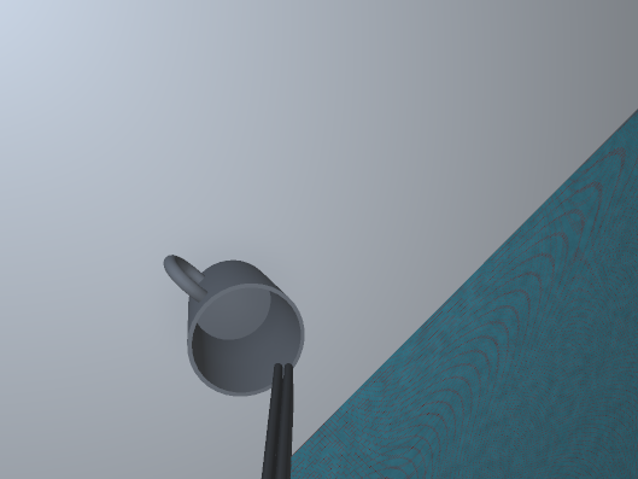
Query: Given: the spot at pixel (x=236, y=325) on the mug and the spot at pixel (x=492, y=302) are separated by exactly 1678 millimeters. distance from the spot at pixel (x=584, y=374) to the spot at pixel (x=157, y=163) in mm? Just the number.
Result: 2508
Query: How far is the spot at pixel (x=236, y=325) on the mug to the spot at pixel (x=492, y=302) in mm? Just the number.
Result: 1678
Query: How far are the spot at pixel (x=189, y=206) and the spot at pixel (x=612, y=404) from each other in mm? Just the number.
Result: 2789
